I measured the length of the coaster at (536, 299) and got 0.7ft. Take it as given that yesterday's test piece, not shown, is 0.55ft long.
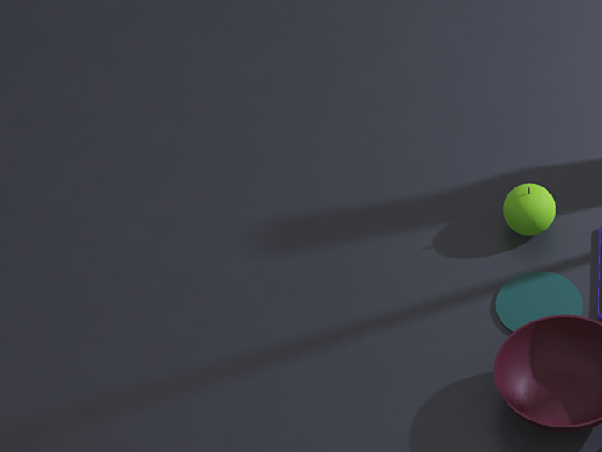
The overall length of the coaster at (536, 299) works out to 0.7ft.
